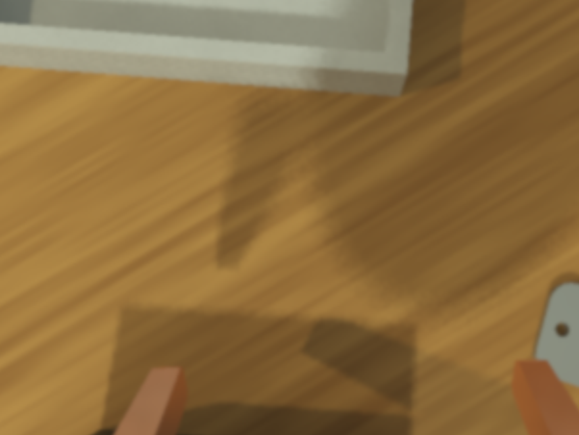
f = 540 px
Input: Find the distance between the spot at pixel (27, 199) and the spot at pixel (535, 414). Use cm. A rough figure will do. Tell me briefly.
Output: Going straight from the spot at pixel (27, 199) to the spot at pixel (535, 414) covers 15 cm.
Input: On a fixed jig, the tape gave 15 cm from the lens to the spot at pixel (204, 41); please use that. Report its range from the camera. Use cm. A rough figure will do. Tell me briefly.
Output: The z-distance from the camera to the spot at pixel (204, 41) is 15 cm.
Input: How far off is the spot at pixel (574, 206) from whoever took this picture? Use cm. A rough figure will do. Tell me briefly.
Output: Along the camera's viewing axis, the spot at pixel (574, 206) is 15 cm out.
